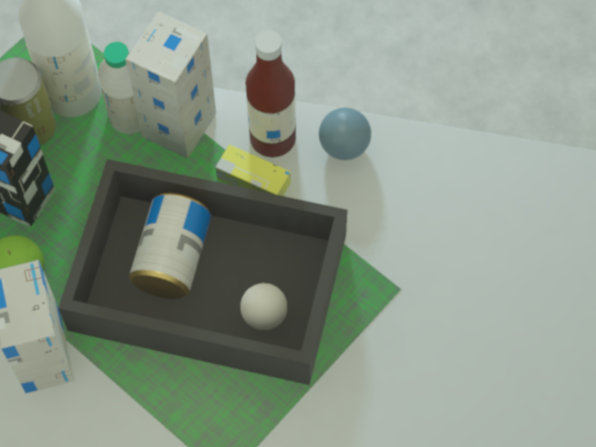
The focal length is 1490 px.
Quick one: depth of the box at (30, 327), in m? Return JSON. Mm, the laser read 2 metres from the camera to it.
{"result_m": 2}

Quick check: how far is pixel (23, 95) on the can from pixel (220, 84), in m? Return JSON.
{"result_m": 1.35}

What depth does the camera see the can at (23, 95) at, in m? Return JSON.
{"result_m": 2.2}

